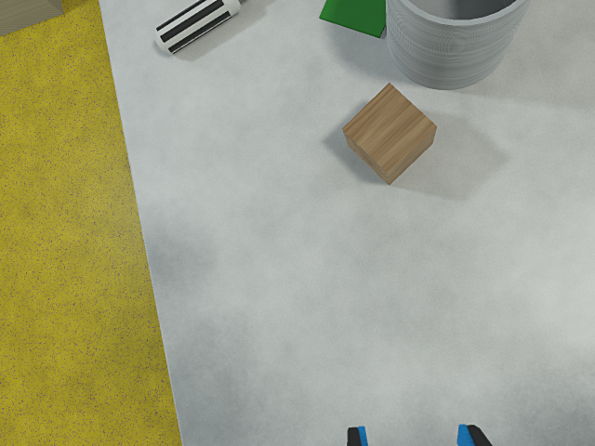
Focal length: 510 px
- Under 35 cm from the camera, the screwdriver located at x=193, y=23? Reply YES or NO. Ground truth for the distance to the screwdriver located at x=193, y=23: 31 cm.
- YES.
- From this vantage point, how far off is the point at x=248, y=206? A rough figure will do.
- 31 cm.
